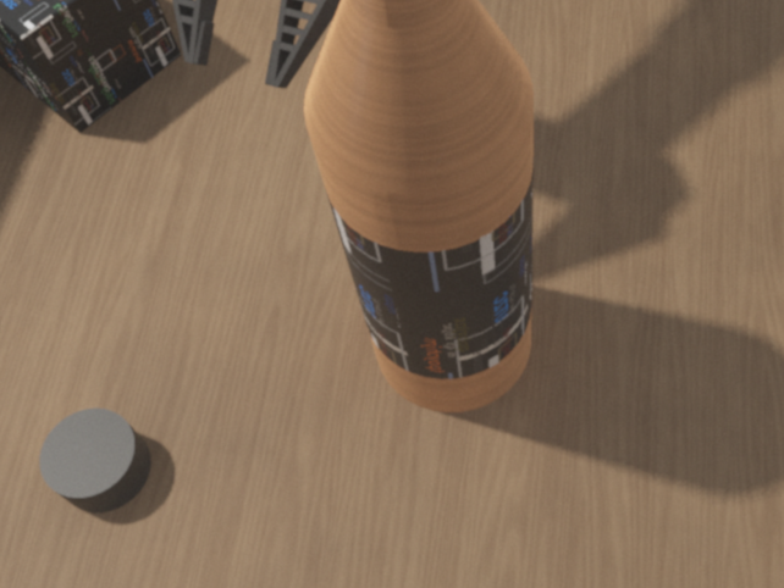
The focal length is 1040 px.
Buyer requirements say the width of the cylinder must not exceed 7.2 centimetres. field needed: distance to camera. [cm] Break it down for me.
Real size: about 4.7 cm
Endpoints: (58, 423), (132, 498)
Size in the image = sqrt((132 - 58)^2 + (498 - 423)^2) = 105 px
Distance from the camera = focal length * real size / size in the image = 1040 * 4.7 / 105 = 46.6 cm
